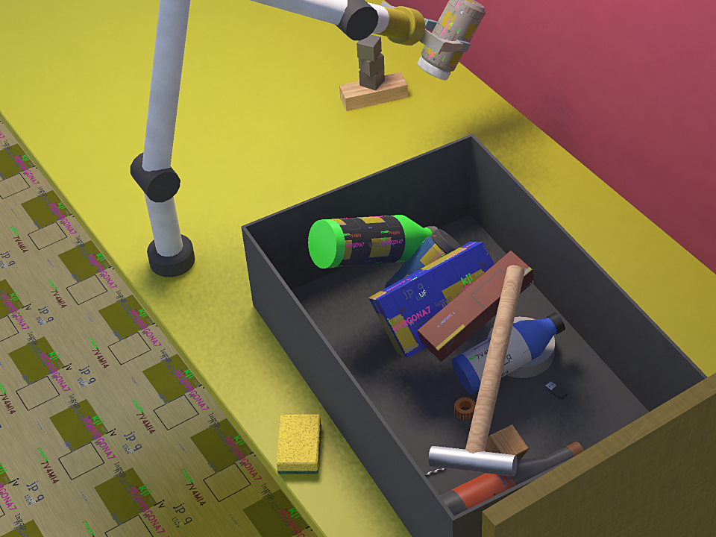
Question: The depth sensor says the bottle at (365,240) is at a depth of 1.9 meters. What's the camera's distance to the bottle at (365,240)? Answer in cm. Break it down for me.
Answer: Depth = 190.0 cm (given)
Answer: 190.0 cm
